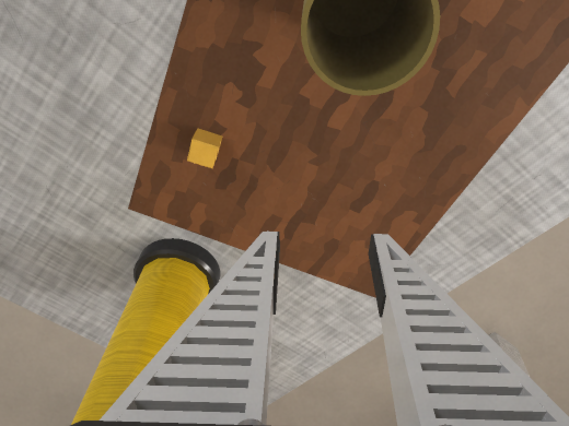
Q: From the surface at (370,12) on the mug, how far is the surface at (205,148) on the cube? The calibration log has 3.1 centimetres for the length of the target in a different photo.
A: I get 16.7 centimetres.
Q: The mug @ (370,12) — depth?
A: Somewhere near 31.3 centimetres.
